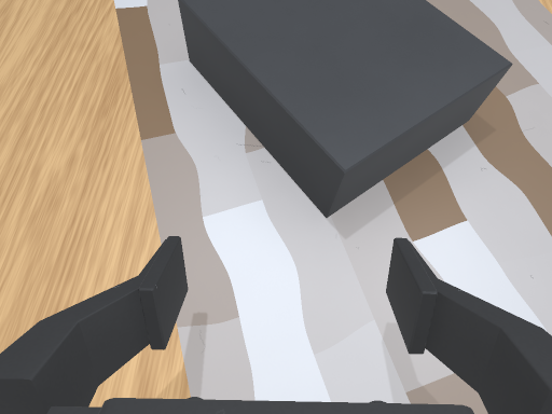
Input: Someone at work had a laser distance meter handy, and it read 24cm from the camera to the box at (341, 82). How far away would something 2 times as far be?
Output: 48cm
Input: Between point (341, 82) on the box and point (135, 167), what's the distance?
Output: 16cm
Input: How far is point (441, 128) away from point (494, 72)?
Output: 4.8cm
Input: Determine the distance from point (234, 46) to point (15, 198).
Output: 18.5cm
